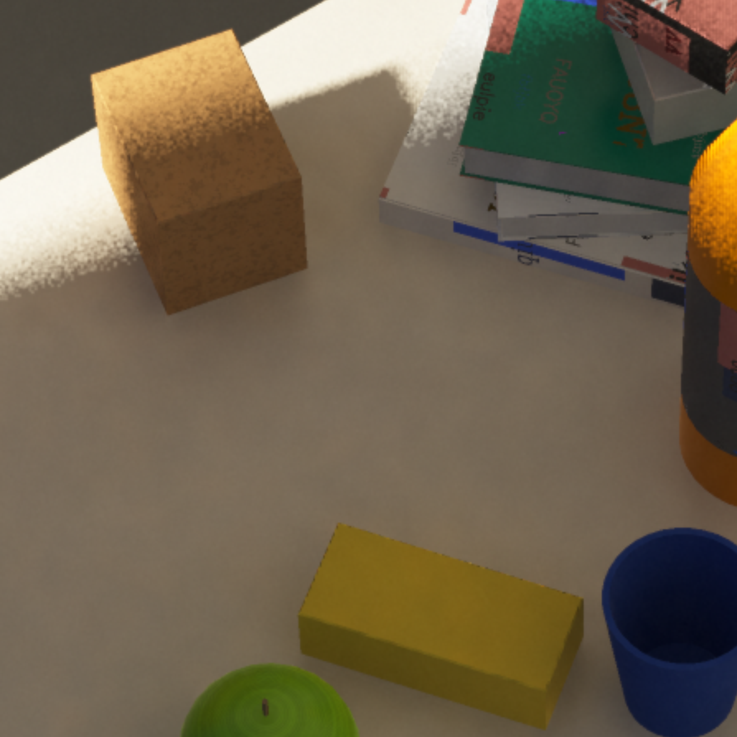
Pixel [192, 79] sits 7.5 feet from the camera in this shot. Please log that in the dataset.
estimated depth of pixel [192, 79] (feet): 7.5
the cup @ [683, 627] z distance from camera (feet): 7.2
